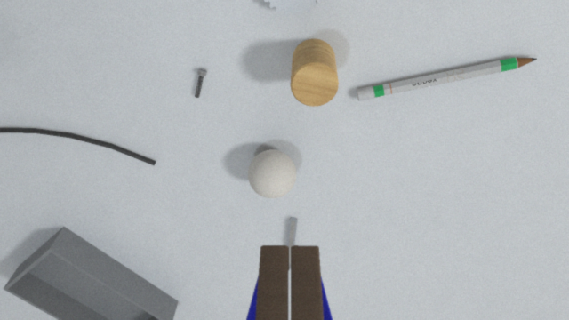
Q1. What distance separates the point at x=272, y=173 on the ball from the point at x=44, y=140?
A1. roughly 8.5 inches

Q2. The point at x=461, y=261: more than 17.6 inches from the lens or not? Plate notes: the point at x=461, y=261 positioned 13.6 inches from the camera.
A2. no

